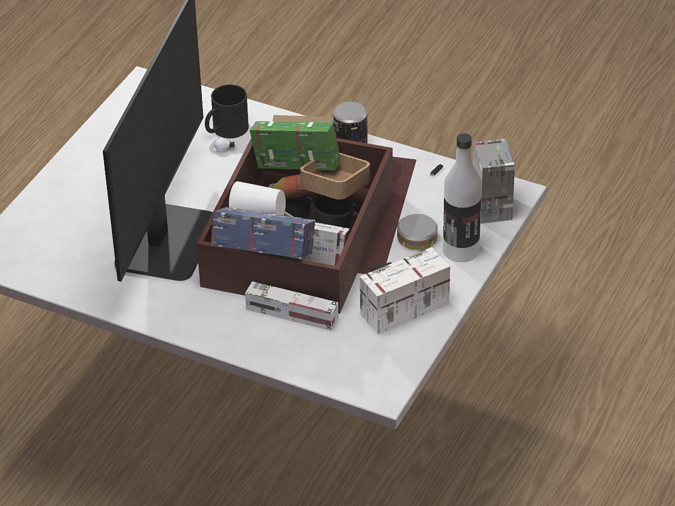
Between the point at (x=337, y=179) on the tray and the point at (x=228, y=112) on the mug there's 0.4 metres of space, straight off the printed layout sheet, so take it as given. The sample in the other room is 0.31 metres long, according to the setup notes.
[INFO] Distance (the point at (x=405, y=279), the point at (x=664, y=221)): 1.6 metres
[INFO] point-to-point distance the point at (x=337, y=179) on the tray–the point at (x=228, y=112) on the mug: 0.4 metres
